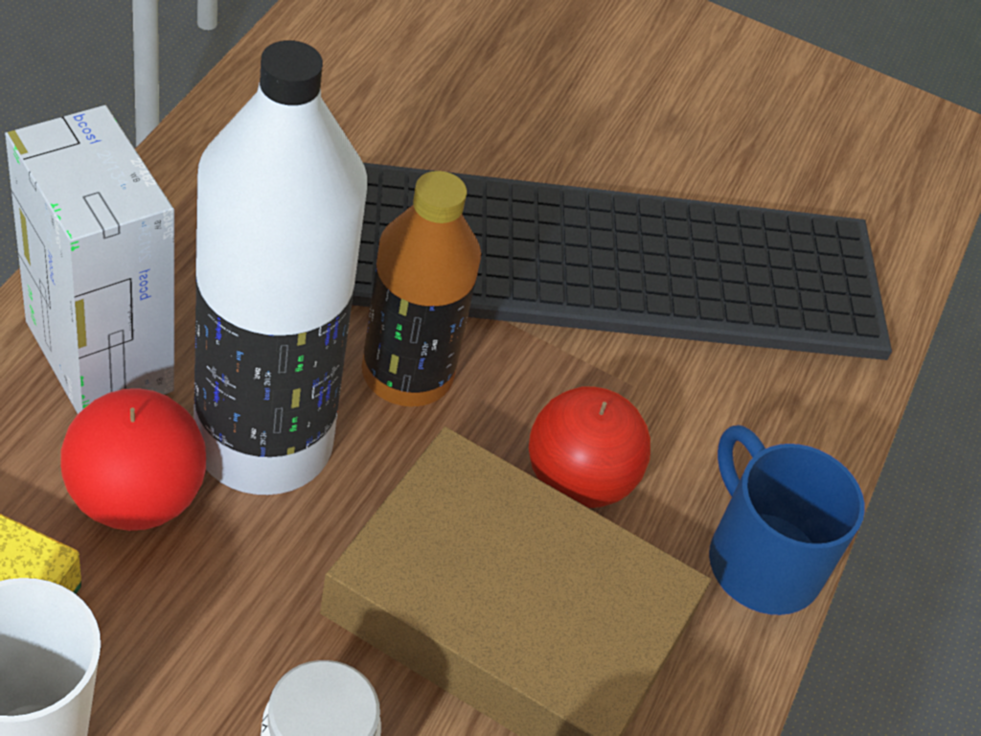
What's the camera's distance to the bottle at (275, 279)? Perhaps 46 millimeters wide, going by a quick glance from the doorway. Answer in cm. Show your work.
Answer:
Actual size ≈ 8.5 cm
Opposite edges: (197, 265), (356, 268)
Size in the image = sqrt((356 - 197)^2 + (268 - 265)^2) = 159 px
Focal length ≈ 1590 px
Distance from the camera = focal length * actual size / size in the image = 1590 * 8.5 / 159 = 85.0 cm
